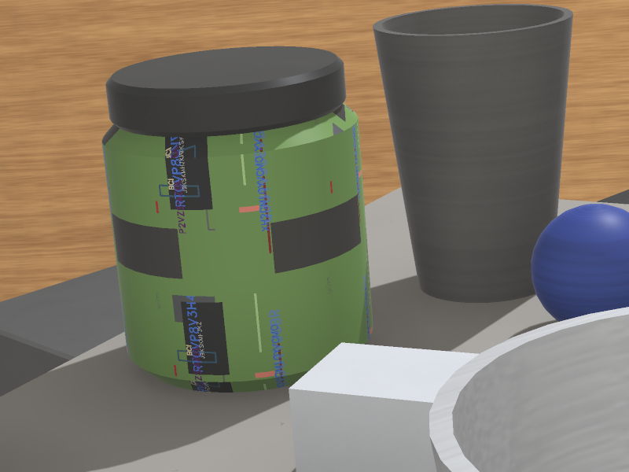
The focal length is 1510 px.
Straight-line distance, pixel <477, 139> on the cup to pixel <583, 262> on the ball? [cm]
6.3 centimeters
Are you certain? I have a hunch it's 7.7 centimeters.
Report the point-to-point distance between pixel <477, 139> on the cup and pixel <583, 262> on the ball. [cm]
6.3 centimeters
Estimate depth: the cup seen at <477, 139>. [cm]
51.8 centimeters
